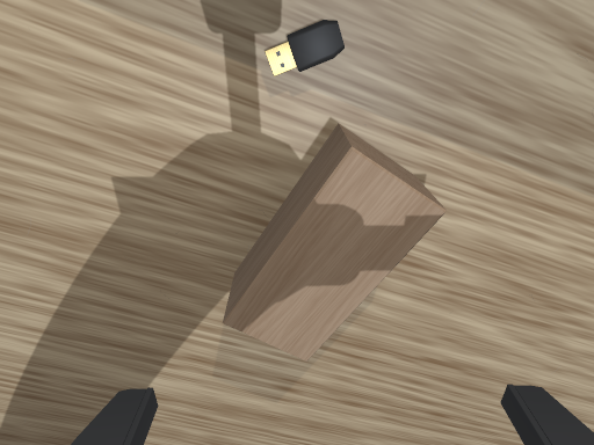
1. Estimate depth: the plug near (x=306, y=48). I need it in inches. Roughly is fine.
The camera is 6 inches from the plug near (x=306, y=48).
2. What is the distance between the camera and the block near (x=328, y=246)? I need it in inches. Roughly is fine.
Its depth is about 7 inches.
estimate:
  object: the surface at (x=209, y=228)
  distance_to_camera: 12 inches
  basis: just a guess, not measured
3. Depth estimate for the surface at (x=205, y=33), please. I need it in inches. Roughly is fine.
Maybe 7 inches.
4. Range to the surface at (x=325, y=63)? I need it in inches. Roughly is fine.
The camera is 7 inches from the surface at (x=325, y=63).
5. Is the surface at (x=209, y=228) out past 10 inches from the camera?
No
